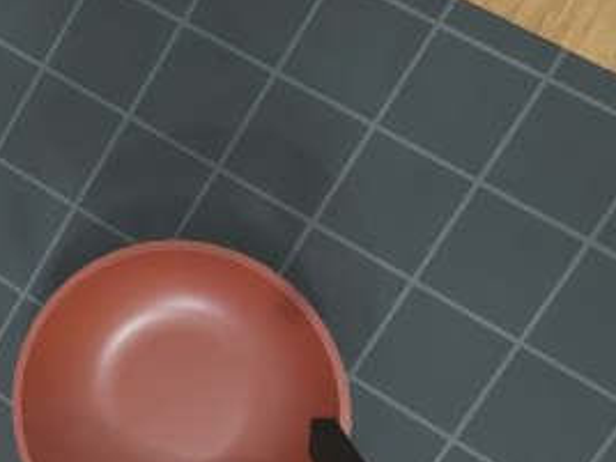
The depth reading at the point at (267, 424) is 20.9 cm.
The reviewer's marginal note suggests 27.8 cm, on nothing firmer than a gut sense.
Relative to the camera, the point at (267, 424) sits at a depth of 20.9 cm.
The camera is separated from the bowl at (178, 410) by 20.8 cm.
